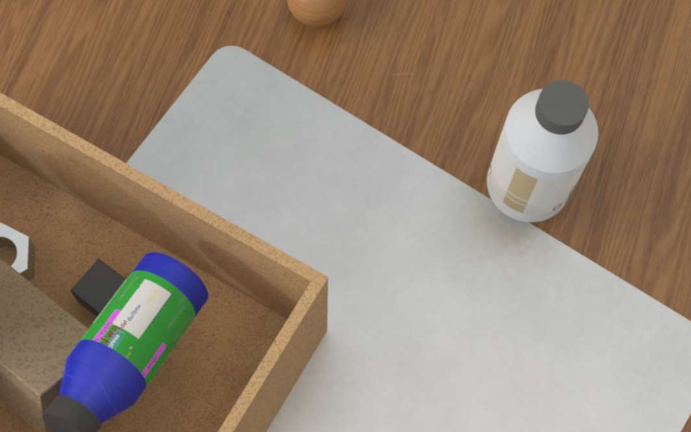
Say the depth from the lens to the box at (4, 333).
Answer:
70.2 centimetres.
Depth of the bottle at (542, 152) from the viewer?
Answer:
72.7 centimetres.
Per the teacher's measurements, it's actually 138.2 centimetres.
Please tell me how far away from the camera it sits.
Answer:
138.2 centimetres.
